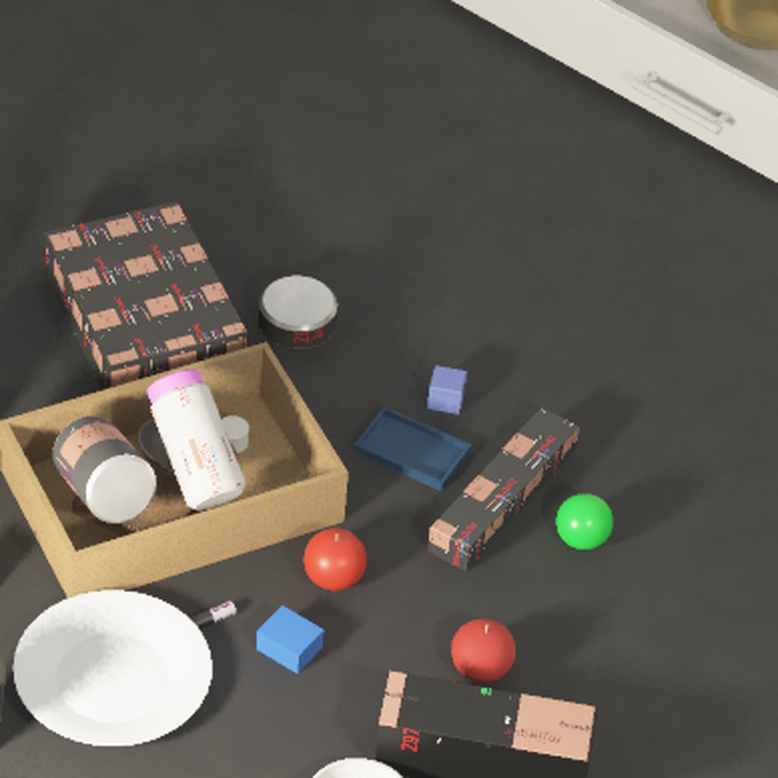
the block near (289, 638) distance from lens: 2.93 metres
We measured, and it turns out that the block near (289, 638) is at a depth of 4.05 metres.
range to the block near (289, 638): 4.05 metres
